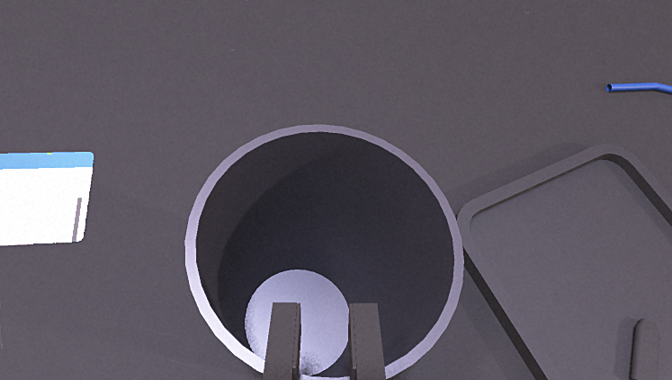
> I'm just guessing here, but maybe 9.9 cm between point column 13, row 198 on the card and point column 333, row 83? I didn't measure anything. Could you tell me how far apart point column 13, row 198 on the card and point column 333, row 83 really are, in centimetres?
19.5
